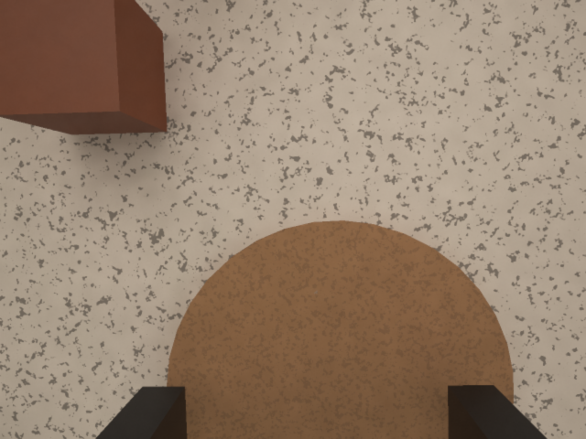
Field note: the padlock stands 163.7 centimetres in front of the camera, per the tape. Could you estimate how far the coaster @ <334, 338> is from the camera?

about 10.7 centimetres

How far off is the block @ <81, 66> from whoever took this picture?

about 8 centimetres

